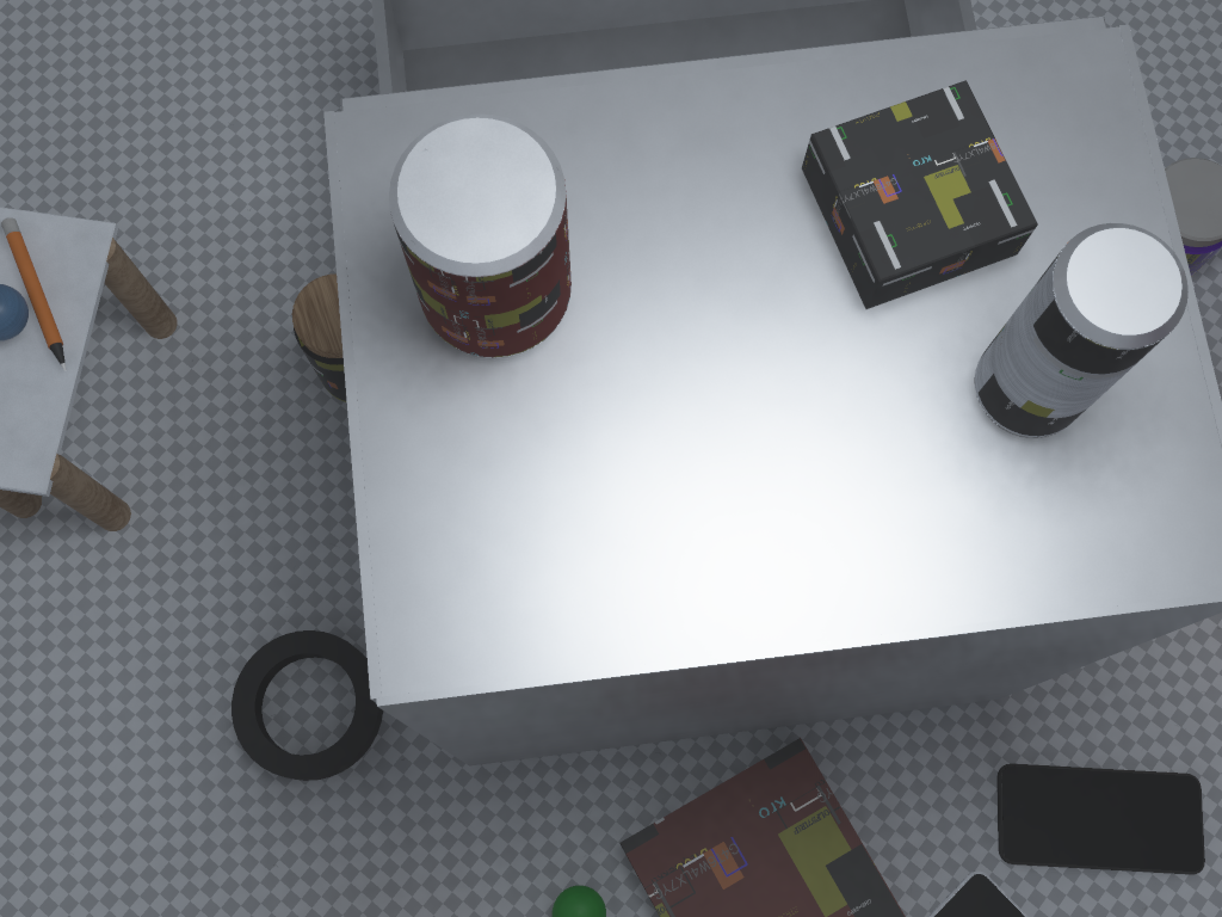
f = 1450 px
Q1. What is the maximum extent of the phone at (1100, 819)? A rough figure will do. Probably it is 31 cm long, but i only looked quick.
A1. Around 15 cm, longest side.

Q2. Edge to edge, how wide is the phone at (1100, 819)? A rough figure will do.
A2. Around 7 cm across.

